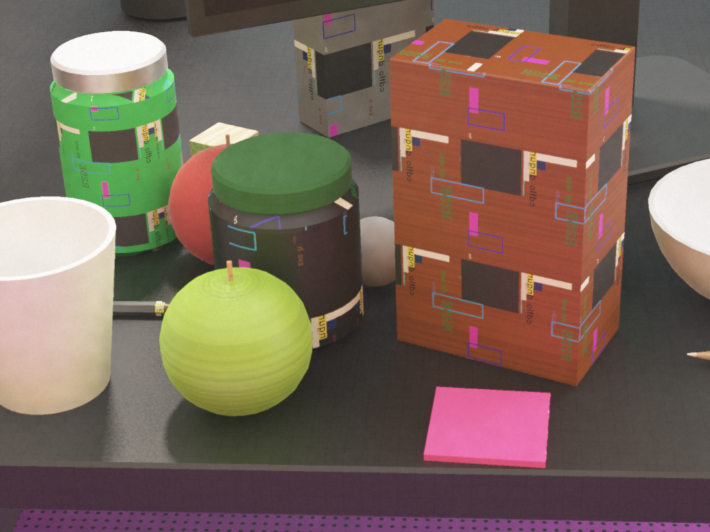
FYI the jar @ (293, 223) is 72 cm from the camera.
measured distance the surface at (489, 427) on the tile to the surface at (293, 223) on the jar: 14 cm
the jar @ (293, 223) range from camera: 72 cm
